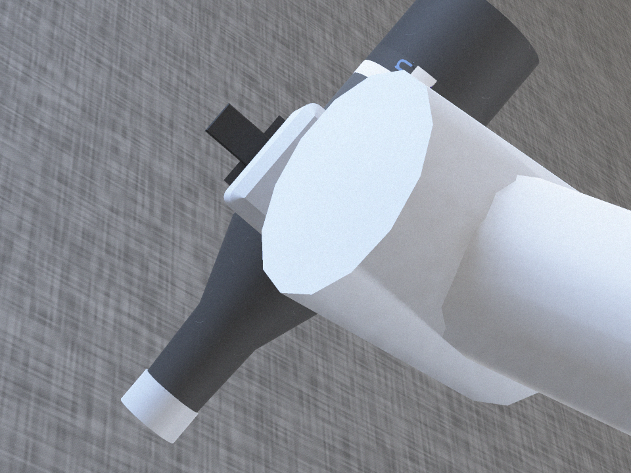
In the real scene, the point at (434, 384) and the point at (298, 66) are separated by 36.1 cm, point to point.
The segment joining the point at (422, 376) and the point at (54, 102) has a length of 38.7 cm.
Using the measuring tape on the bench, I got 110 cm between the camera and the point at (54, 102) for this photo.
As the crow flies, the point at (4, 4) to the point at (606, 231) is 88.1 cm.
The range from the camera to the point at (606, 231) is 32.6 cm.
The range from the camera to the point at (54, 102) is 110 cm.
